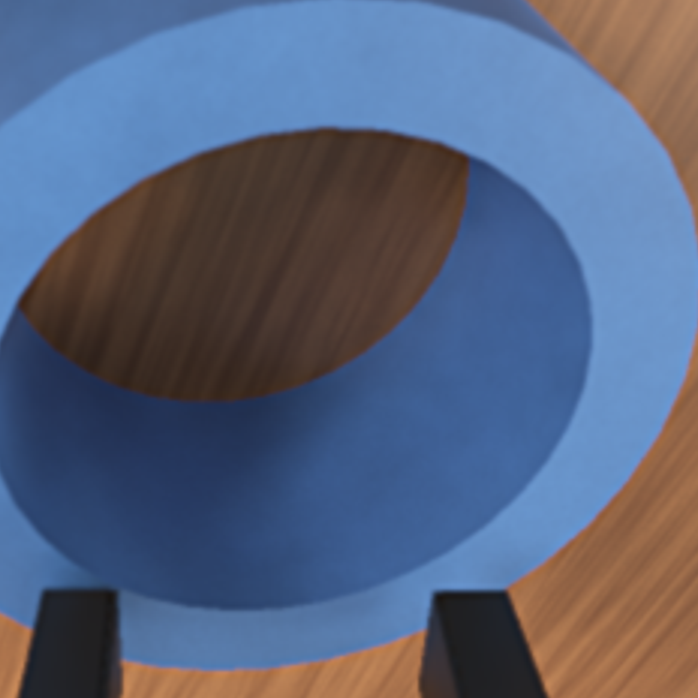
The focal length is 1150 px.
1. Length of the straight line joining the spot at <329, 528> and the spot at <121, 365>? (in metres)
0.046 m
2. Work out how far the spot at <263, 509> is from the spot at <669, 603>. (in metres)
0.126 m
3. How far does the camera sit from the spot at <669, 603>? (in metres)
0.269 m
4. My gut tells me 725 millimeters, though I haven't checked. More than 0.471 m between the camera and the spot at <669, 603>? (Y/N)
N
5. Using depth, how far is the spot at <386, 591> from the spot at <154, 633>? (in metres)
0.034 m
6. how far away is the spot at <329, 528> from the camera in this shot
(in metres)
0.178 m
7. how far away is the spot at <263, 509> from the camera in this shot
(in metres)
0.182 m
